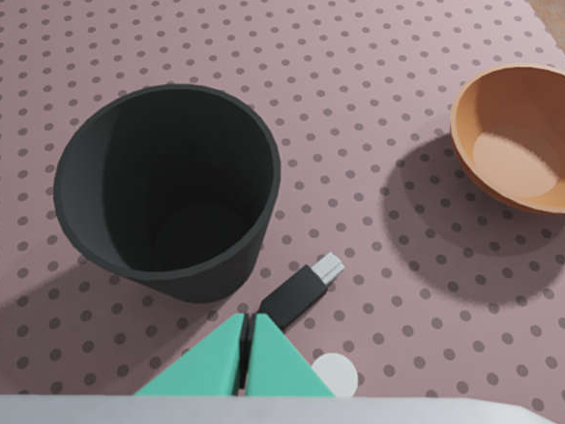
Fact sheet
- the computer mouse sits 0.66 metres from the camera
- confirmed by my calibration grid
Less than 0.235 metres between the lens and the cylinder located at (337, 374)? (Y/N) Y.
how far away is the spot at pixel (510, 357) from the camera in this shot 0.228 metres.
